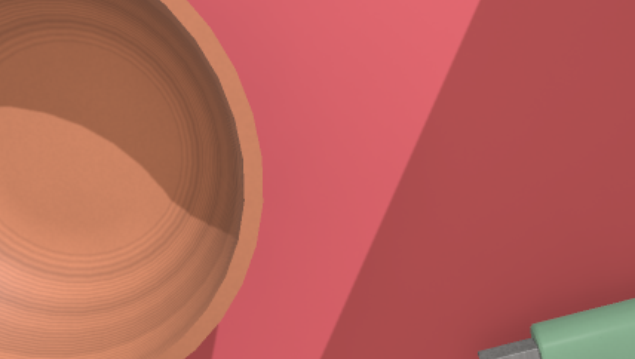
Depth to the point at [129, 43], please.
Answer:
11.4 centimeters
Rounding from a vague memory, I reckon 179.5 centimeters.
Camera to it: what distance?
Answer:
11.4 centimeters
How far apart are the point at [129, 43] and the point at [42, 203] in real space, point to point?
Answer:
3.8 centimeters
